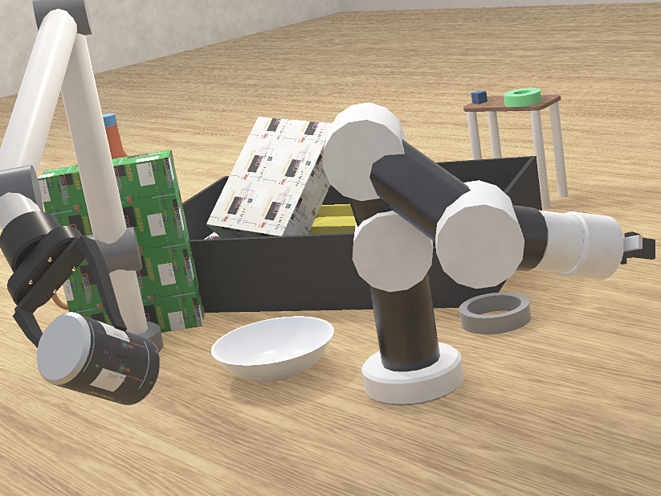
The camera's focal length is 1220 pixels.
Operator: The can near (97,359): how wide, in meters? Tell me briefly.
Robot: Around 0.07 metres, I'd say.
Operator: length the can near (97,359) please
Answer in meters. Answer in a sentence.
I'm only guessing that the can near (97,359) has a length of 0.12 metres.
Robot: I'd put the can near (97,359) at 0.13 metres.
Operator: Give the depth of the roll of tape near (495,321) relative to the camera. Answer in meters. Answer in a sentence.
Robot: The camera is 1.67 metres from the roll of tape near (495,321).
